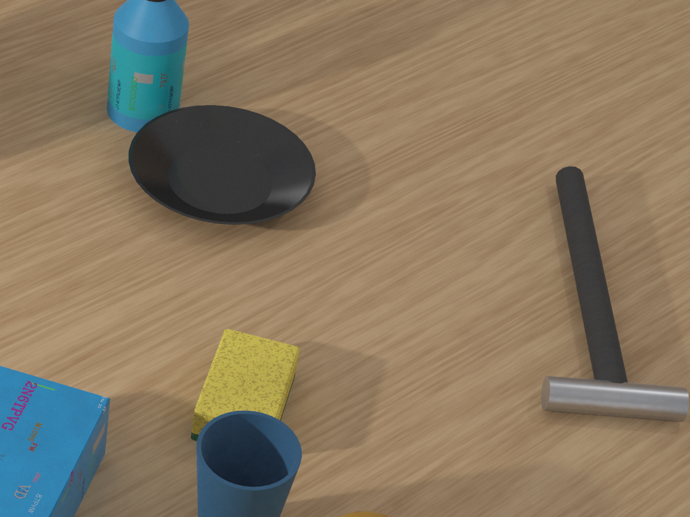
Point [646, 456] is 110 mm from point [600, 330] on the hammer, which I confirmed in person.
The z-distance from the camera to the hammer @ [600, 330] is 1337 mm.
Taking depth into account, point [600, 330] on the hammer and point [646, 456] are 110 mm apart.
